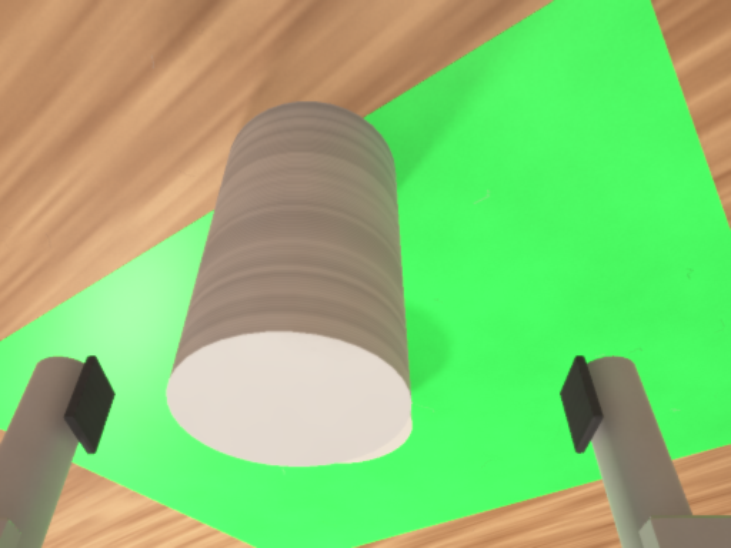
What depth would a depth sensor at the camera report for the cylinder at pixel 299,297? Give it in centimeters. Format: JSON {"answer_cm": 10.1}
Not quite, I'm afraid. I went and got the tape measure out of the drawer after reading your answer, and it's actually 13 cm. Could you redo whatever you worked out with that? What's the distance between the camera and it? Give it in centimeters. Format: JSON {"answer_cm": 13}
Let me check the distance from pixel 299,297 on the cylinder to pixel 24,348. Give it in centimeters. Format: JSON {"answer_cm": 20.3}
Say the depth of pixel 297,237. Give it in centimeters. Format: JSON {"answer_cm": 14.3}
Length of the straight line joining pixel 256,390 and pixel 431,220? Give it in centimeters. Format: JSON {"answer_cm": 10.8}
